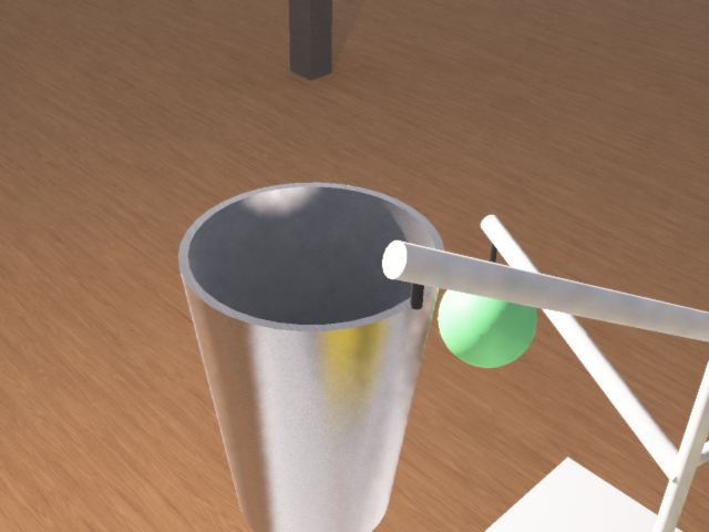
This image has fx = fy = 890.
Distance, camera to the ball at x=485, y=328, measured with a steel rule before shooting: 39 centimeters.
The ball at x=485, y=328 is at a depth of 39 centimeters.
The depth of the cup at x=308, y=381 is 20.8 centimeters.
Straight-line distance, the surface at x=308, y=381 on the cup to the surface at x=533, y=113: 237.2 centimeters.
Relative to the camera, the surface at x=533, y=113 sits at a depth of 248 centimeters.
